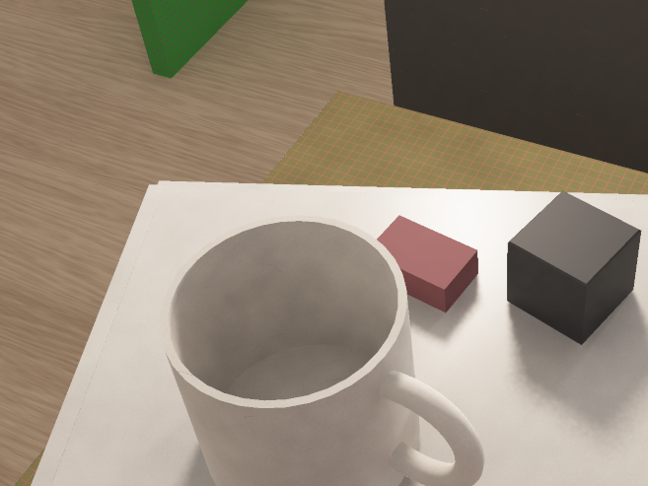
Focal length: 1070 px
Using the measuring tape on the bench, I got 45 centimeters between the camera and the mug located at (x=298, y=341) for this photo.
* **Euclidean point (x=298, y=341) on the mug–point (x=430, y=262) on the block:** 7 centimeters.
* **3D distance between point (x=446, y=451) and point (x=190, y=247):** 16 centimeters.
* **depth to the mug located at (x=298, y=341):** 45 centimeters.
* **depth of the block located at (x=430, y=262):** 46 centimeters.
